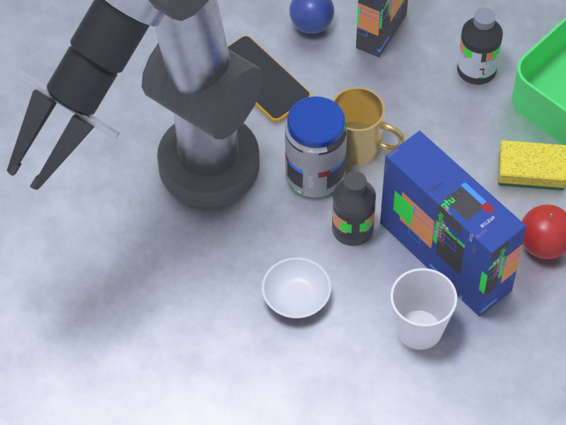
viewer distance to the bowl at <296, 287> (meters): 2.23
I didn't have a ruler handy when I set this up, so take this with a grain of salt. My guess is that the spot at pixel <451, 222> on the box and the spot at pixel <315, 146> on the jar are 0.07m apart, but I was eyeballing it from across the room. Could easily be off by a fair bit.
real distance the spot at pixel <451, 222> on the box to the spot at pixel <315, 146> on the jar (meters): 0.22
